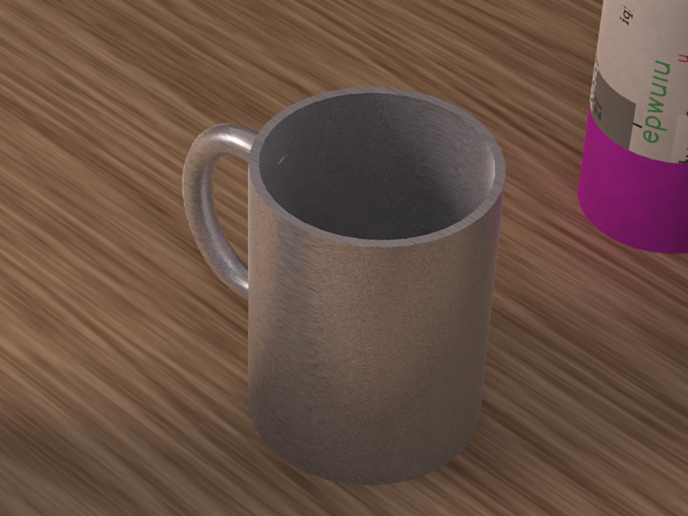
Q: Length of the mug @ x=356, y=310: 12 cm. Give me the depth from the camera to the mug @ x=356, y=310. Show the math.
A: Real span ≈ 12.0 cm (as stated)
Edges: (317, 94), (430, 471)
Apparent span = √((430 − 317)² + (471 − 94)²) = 394 px
Focal length ≈ 2080 px
Distance from the camera = focal length × real span / apparent span = 2080 × 12.0 / 394 = 63.4 cm
